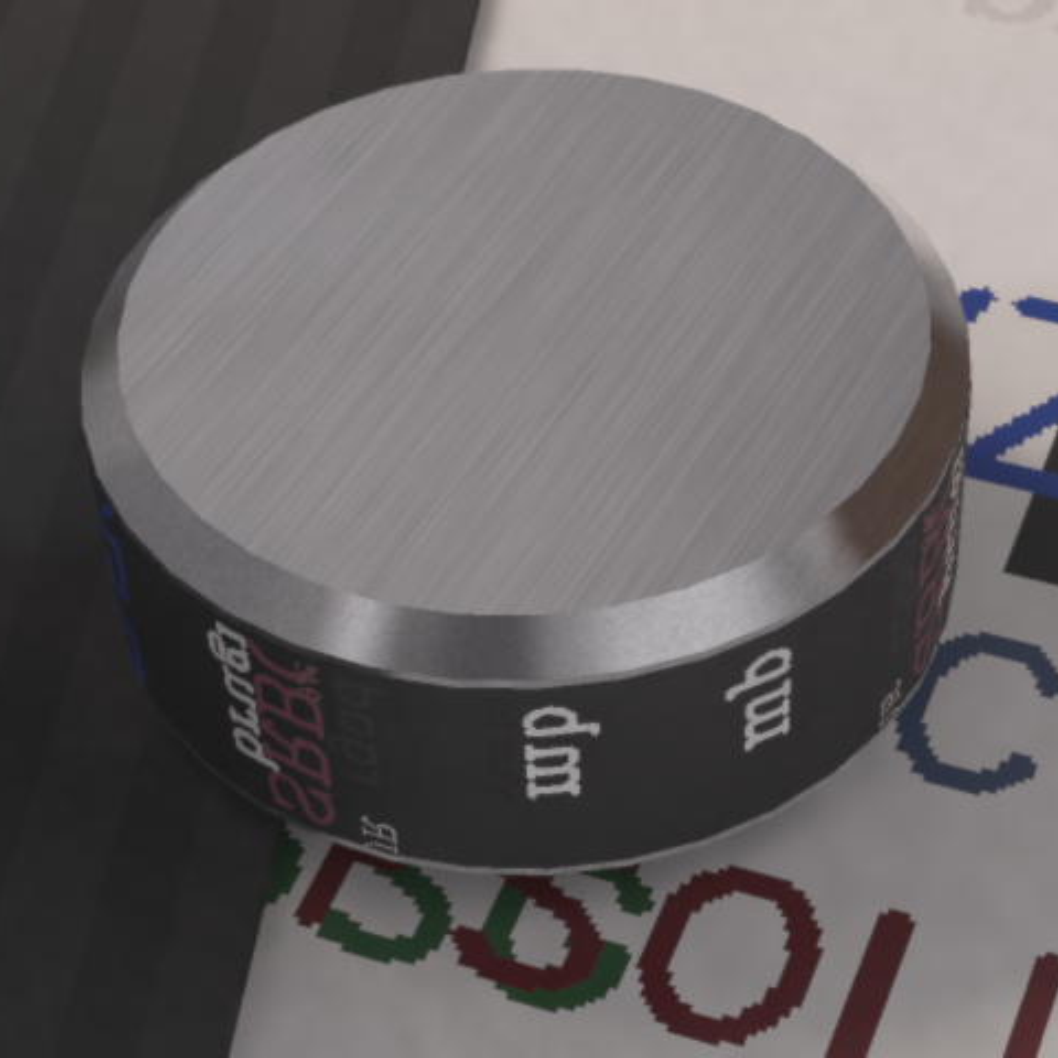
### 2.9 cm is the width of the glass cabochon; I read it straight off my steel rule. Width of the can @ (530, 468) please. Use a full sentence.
The can @ (530, 468) has a width of 8.1 cm.

